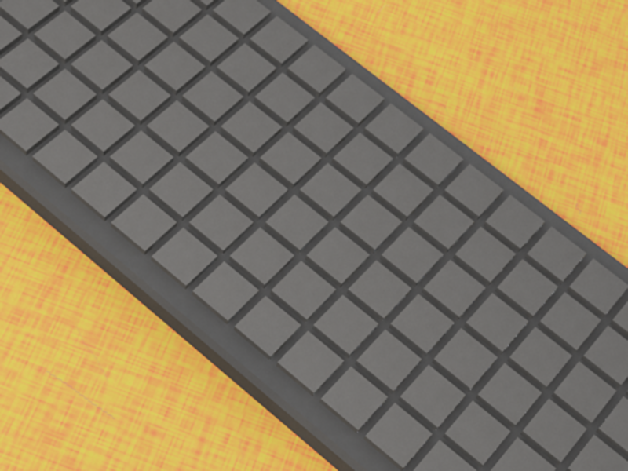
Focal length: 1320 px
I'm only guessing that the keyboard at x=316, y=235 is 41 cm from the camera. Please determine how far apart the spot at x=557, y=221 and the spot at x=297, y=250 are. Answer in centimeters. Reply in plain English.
Measured point to point, the spot at x=557, y=221 and the spot at x=297, y=250 are 10 centimetres apart.
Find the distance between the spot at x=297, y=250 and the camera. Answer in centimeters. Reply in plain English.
The distance between the lens and the spot at x=297, y=250 is 46.4 centimetres.
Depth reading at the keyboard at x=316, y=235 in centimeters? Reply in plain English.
The z-distance from the camera to the keyboard at x=316, y=235 is 46.9 centimetres.
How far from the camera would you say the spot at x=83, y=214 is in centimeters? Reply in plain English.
The range from the camera to the spot at x=83, y=214 is 45.9 centimetres.
